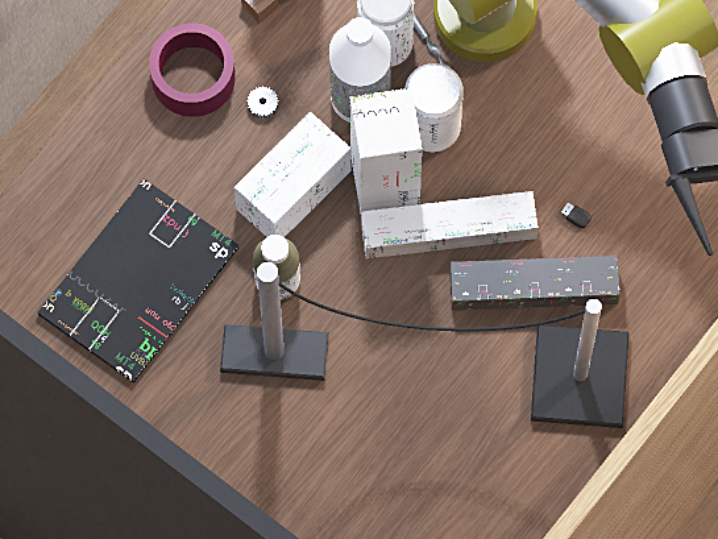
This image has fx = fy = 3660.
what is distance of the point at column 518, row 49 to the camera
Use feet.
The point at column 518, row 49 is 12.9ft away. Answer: 12.9ft.
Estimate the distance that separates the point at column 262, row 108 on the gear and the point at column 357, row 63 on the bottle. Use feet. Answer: Straight line: 0.6ft.
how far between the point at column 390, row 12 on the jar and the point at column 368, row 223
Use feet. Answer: Straight line: 0.7ft.
